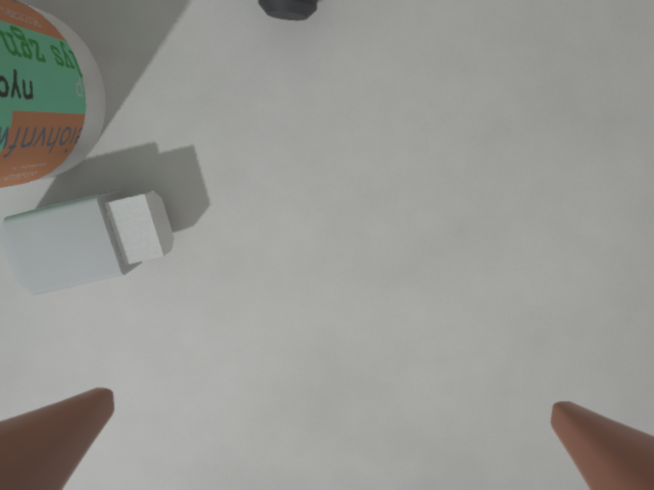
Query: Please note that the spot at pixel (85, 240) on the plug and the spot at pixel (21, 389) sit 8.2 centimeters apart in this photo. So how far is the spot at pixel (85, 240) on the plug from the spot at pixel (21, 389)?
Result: 8.2 centimeters
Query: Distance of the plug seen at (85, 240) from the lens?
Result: approximately 17.5 centimeters
